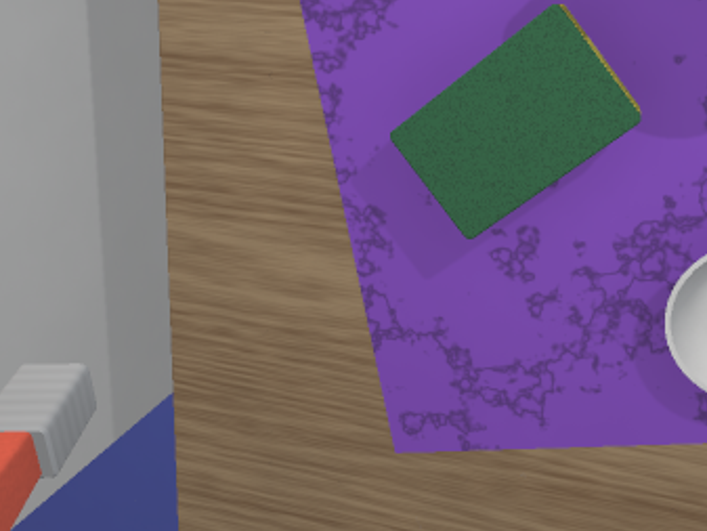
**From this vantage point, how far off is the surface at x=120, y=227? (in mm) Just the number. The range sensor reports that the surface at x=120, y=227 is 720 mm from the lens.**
720

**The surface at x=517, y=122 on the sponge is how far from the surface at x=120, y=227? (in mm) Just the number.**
443

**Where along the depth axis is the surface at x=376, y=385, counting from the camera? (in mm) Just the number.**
512

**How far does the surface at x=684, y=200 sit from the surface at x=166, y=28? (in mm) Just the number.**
326

